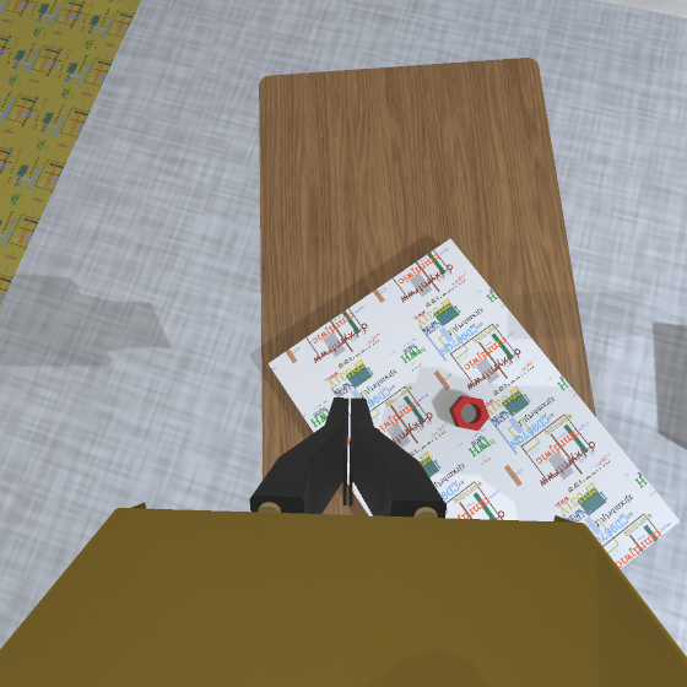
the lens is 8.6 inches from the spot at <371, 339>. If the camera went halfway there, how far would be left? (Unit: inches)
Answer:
4.3 inches.
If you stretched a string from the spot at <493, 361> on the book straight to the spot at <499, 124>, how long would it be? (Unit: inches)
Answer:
6.8 inches.
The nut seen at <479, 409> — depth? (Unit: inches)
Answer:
8 inches.
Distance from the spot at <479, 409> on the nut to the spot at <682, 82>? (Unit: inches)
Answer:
11.2 inches.
